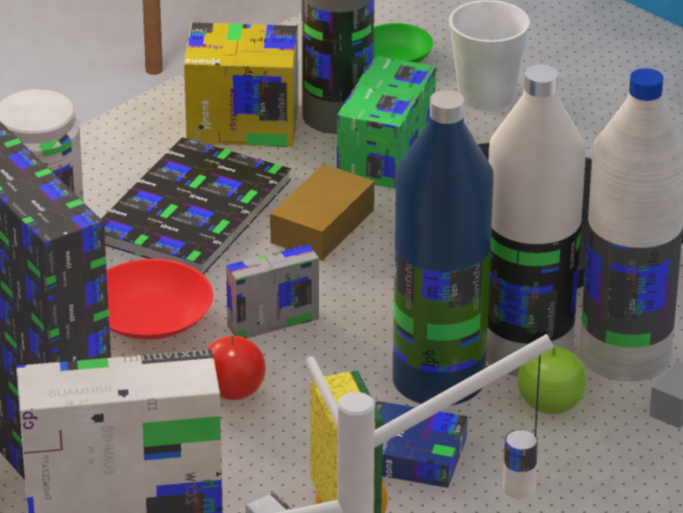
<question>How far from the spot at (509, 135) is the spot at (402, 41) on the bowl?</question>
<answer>0.62 m</answer>
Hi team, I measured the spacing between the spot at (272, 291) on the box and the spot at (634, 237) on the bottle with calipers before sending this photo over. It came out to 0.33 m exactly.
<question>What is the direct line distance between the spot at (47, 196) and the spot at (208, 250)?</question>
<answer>0.42 m</answer>
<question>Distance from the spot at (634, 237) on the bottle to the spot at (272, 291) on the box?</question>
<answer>0.33 m</answer>
